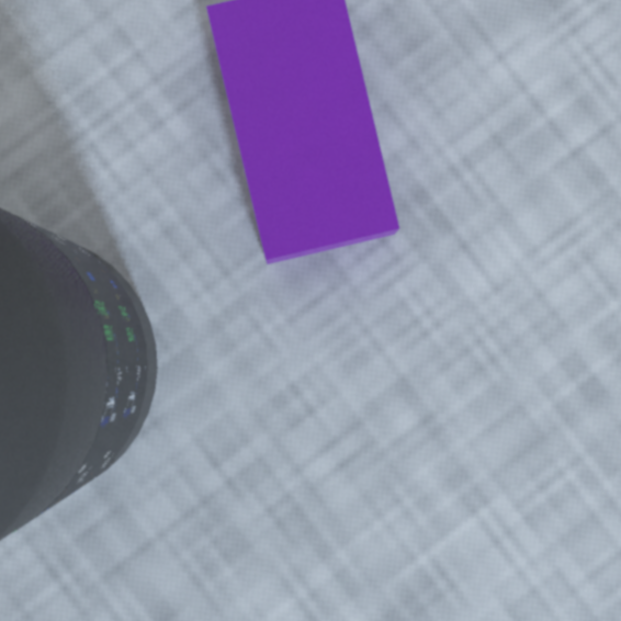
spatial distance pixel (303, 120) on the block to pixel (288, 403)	0.096 m.
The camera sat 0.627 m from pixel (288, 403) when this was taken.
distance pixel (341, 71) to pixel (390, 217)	0.053 m.
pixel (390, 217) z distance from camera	0.596 m.
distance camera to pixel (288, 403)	0.627 m.
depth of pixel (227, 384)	0.627 m.
